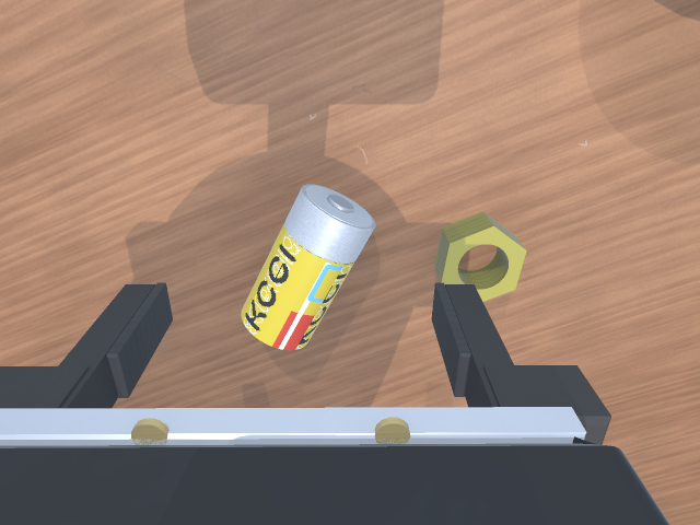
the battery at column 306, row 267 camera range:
14.5 centimetres
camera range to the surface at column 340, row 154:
15.6 centimetres
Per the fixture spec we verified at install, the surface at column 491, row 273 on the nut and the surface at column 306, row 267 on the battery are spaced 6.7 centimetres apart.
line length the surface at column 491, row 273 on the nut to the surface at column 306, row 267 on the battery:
6.7 centimetres
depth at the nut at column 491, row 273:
16.8 centimetres
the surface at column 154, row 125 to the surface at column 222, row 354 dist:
9 centimetres
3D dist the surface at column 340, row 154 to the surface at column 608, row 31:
8.6 centimetres
